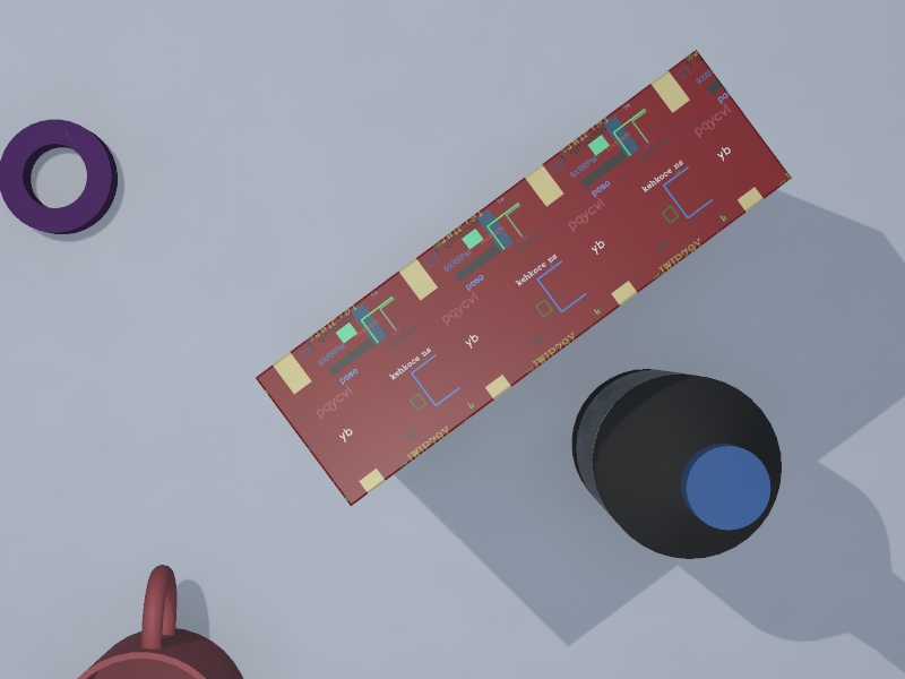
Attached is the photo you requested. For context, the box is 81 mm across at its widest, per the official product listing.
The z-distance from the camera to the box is 1020 mm.
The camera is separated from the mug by 1340 mm.
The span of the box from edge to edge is 81 mm.
